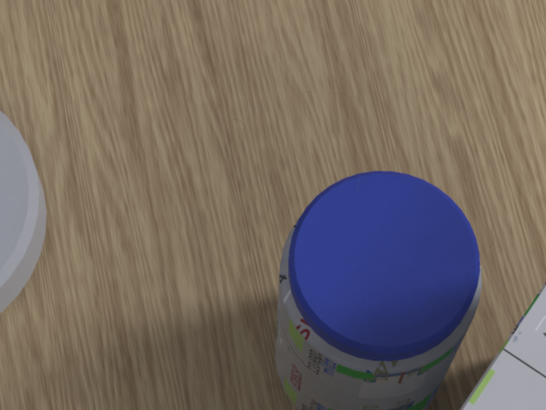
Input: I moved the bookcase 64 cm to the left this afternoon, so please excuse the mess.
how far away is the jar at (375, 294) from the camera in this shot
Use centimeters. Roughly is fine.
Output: Approx. 57 cm.
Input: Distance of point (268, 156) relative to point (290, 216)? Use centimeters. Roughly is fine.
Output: Approx. 3 cm.
